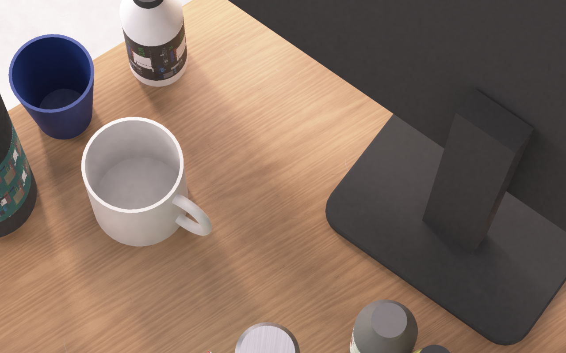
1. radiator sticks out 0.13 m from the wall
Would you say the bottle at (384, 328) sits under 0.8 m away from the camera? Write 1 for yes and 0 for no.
0
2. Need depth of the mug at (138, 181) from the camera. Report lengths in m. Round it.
roughly 1.5 m
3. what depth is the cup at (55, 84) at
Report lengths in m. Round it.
roughly 1.5 m
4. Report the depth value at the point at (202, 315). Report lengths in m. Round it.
roughly 1.4 m
